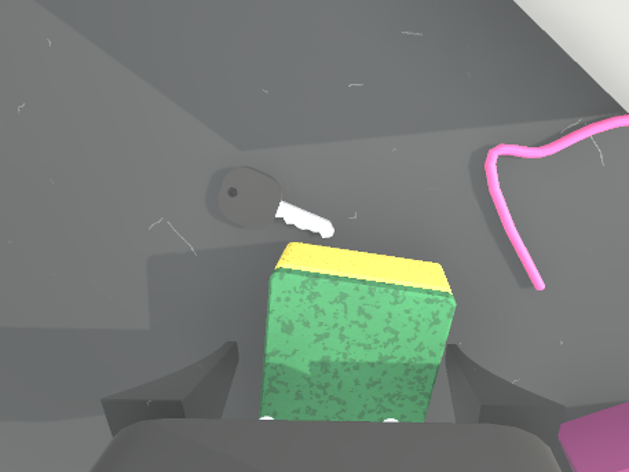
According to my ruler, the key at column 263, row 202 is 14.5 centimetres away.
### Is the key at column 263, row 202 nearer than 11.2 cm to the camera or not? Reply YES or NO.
NO

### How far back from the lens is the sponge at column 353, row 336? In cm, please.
12.9 cm

